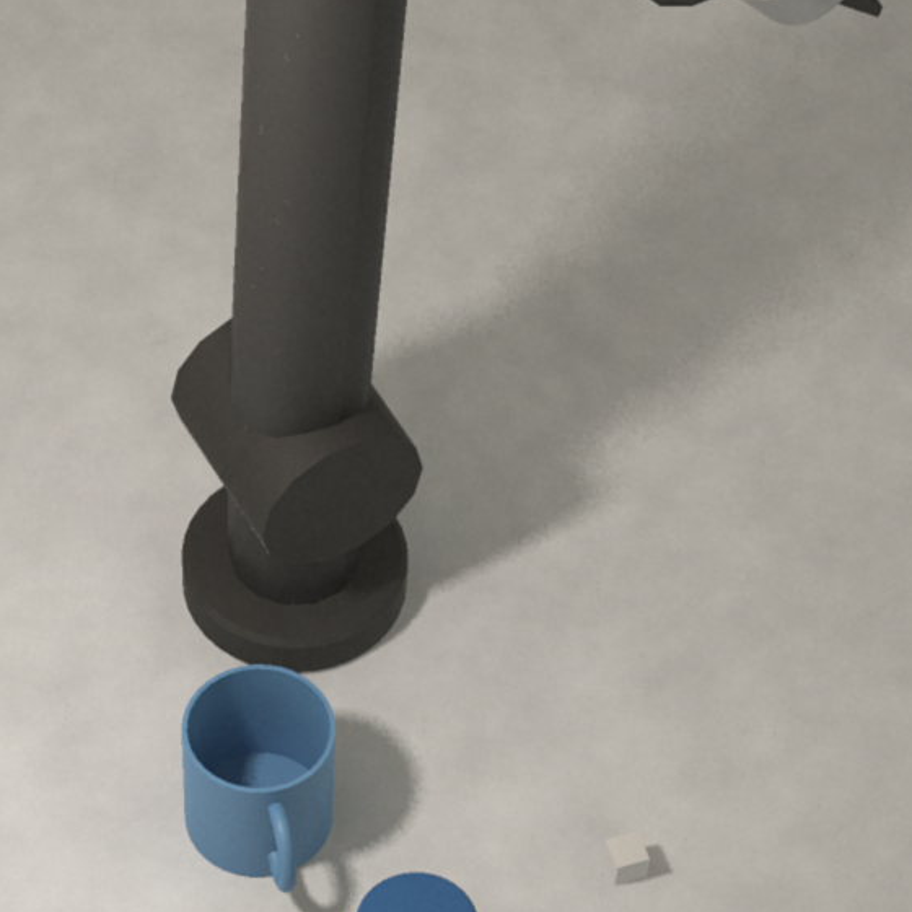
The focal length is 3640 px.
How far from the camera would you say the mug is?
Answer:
2.24 meters
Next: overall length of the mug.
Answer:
0.13 meters
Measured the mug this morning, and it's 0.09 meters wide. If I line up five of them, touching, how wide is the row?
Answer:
0.45 meters
